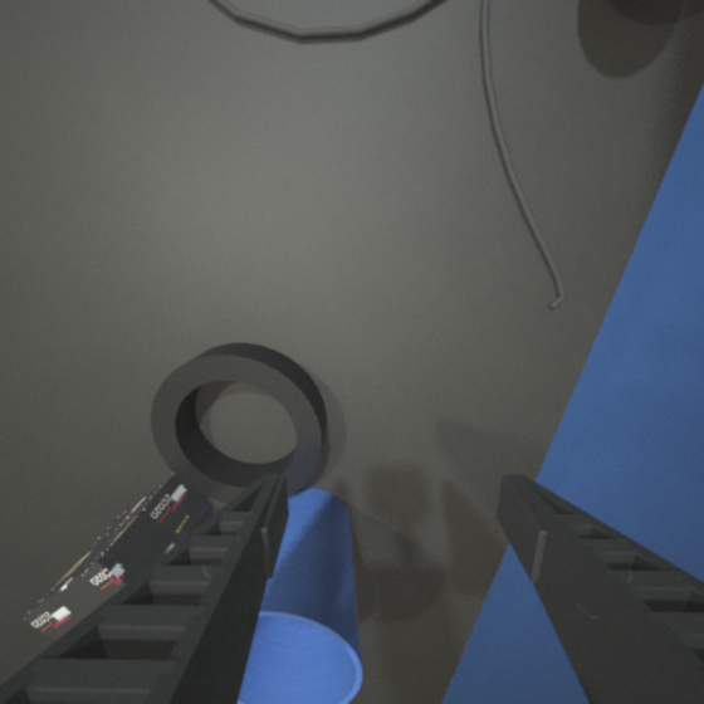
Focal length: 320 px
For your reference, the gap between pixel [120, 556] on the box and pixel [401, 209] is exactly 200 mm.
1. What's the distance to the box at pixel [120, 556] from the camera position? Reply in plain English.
The camera is separated from the box at pixel [120, 556] by 143 mm.
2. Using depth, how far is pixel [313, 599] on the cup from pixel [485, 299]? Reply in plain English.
The Euclidean distance from pixel [313, 599] on the cup to pixel [485, 299] measures 146 mm.
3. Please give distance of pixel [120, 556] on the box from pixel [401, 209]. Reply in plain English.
Straight-line distance, pixel [120, 556] on the box to pixel [401, 209]: 200 mm.
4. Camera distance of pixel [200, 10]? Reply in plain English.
The depth of pixel [200, 10] is 122 mm.
